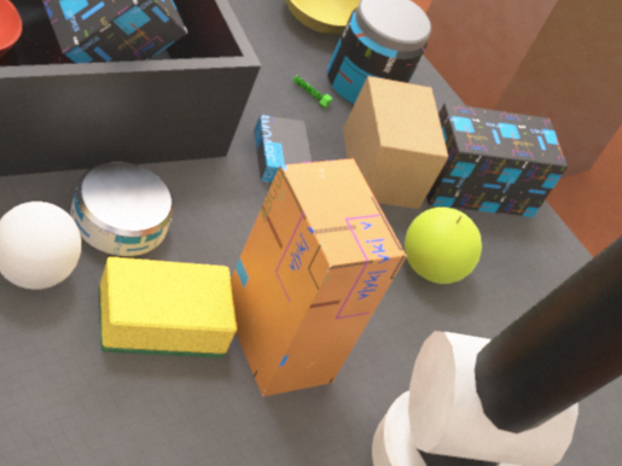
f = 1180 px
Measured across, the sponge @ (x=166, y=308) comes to 74 mm.
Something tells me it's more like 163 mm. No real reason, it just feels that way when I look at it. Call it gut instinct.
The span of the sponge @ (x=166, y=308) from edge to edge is 74 mm.
